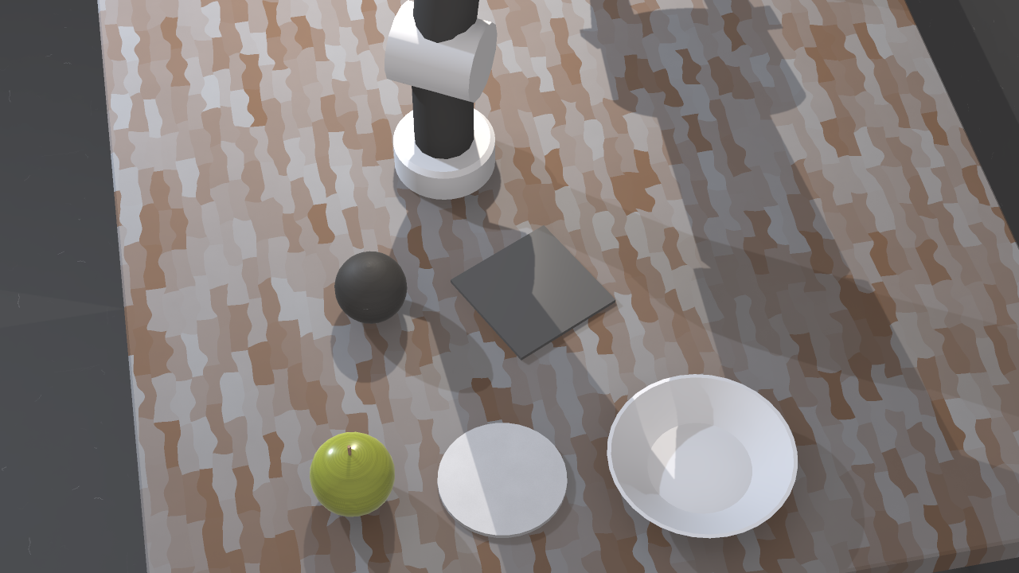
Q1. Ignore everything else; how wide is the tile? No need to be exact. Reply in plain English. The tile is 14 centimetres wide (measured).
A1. For the tile, the width is 14 centimetres.

